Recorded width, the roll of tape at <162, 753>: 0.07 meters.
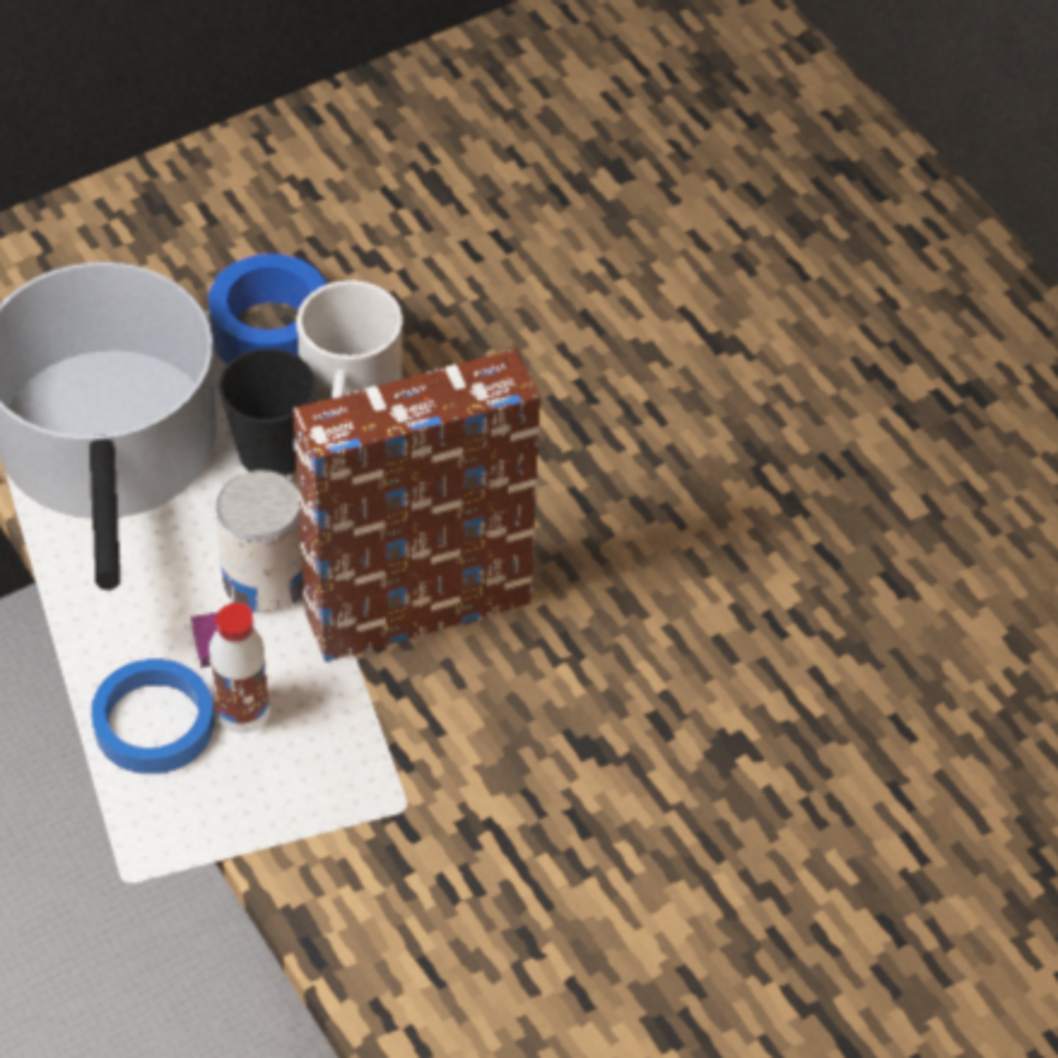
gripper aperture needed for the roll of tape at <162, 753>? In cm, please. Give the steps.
Real size = 7.0 cm (as stated)
So the width is 7.0 cm.
